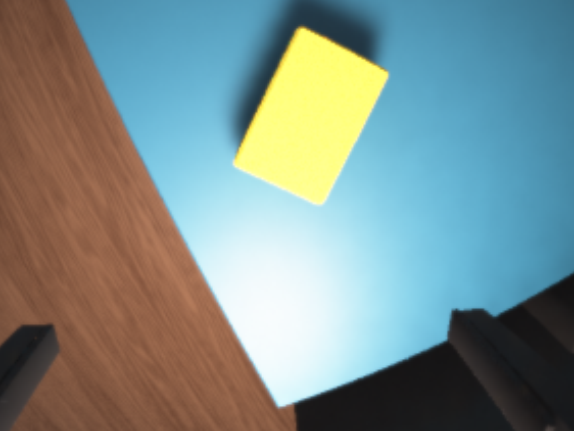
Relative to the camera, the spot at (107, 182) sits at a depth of 109.8 cm.
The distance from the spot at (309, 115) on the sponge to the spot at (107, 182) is 96.9 cm.
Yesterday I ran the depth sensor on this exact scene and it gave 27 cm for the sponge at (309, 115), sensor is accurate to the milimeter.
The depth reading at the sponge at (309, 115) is 27 cm.
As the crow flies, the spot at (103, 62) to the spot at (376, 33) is 19.6 cm.
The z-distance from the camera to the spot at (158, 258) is 119 cm.
